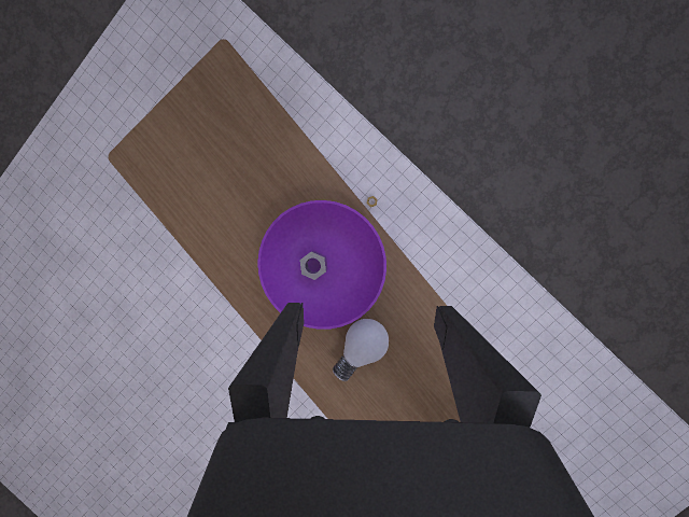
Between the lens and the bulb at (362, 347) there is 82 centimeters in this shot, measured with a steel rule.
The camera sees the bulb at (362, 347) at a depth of 82 centimeters.
